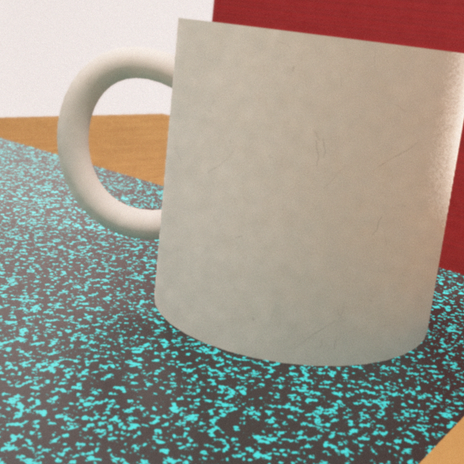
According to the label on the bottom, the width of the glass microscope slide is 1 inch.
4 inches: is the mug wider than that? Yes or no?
yes

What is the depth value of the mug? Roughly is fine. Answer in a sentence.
The distance from the camera to the mug is 8 inches.

